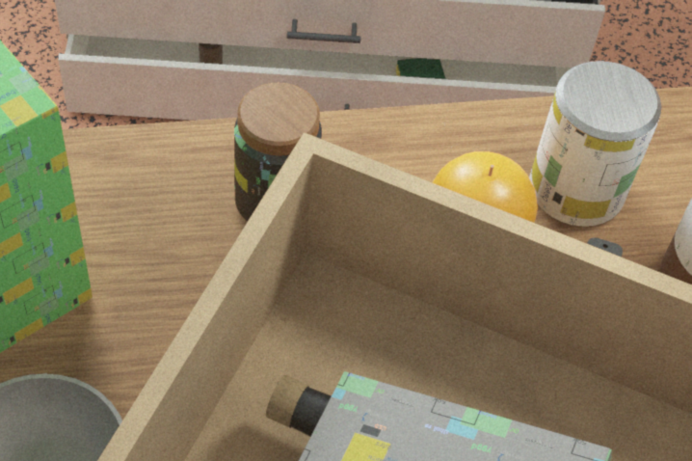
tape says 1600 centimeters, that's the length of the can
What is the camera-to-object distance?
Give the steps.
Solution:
1600 centimeters can't be right, so I'll go by the picture.
Real size ≈ 12.5 cm
Edges: (567, 224), (620, 64)
Size in pixels = √((620 - 567)² + (224 - 64)²) = 169 px
Focal length ≈ 1250 px
Depth = focal length · real size / size in pixels = 1250 · 12.5 / 169 = 92.5 cm
